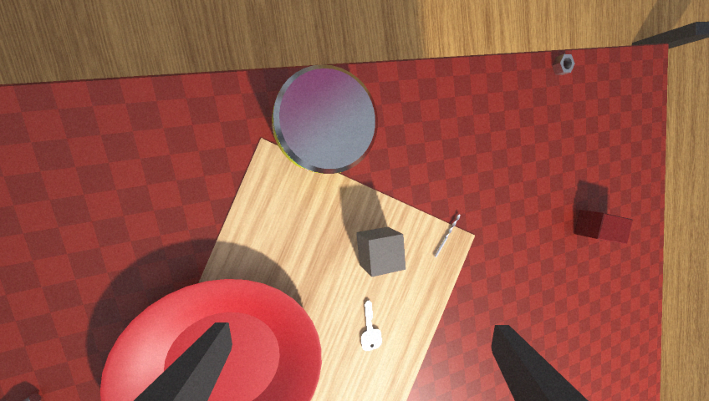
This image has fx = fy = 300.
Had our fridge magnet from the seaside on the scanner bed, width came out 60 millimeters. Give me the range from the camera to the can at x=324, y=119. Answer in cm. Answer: ~23.3cm
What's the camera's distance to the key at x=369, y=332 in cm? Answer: ~30.2cm
